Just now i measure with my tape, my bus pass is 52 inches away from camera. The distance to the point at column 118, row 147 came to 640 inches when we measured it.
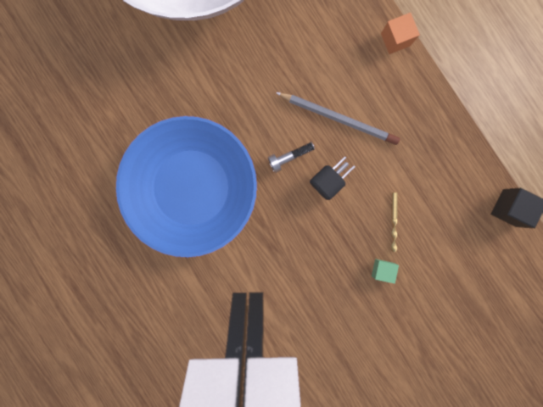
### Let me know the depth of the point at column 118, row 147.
I think there's been a mix-up: it looks like 15.1 inches, not 640 inches.

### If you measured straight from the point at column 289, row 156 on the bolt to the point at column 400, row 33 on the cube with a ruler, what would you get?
6.5 inches

